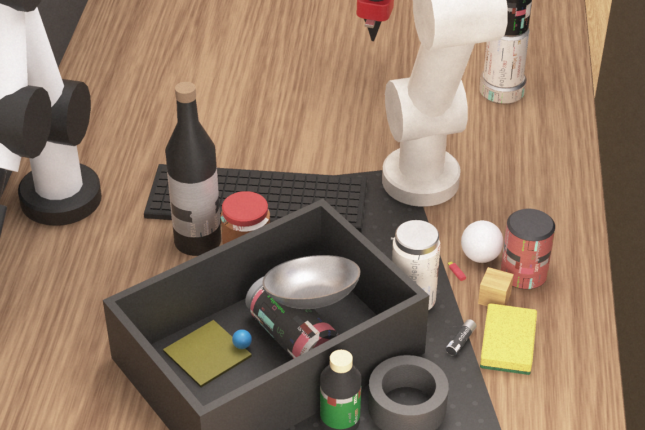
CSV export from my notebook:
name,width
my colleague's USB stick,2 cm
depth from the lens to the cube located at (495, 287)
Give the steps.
Real size ≈ 4.7 cm
Edges: (480, 285), (510, 292)
Apparent size = √((510 − 480)² + (292 − 285)²) = 31 px
Focal length ≈ 1300 px
Depth = focal length × real size / apparent size = 1300 × 4.7 / 31 = 197.1 cm
